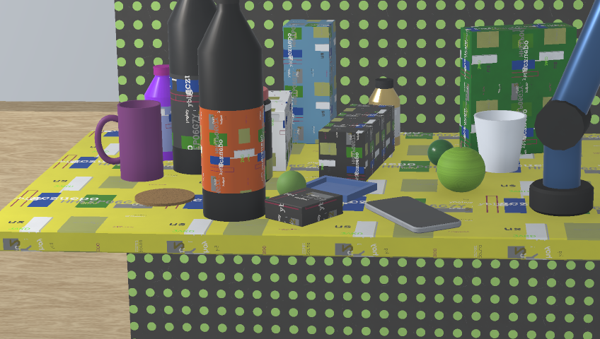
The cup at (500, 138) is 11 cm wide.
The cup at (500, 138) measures 11 cm across.
